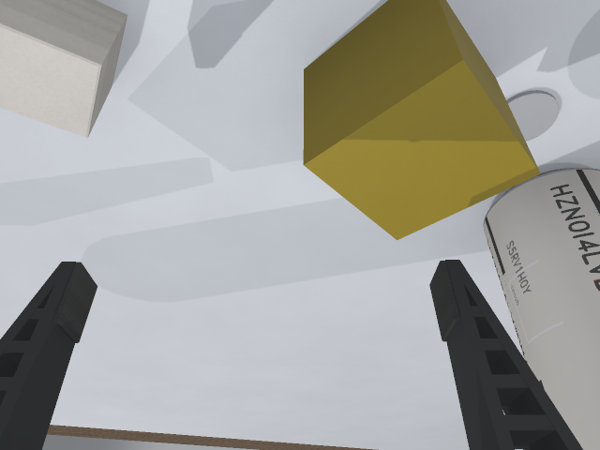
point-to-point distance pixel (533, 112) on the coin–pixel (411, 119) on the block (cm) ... 7.2
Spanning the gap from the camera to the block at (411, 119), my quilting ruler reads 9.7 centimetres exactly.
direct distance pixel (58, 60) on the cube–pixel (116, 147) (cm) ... 5.8
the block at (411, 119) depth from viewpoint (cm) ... 9.7
